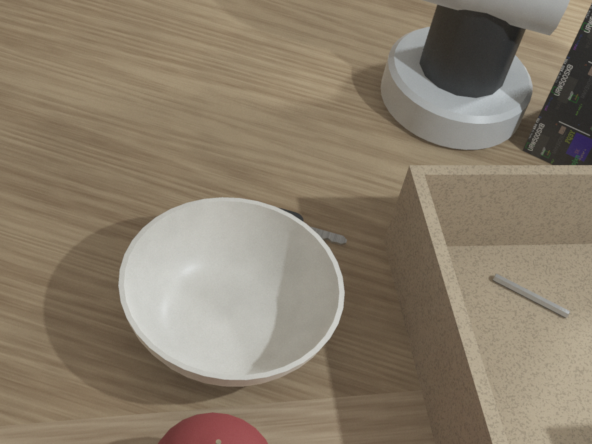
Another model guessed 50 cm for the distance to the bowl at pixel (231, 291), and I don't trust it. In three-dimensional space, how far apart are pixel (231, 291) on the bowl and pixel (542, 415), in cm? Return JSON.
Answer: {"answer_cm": 20.4}
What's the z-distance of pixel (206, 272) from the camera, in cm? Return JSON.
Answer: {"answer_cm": 56.4}
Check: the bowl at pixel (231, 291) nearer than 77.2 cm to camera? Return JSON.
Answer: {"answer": true}
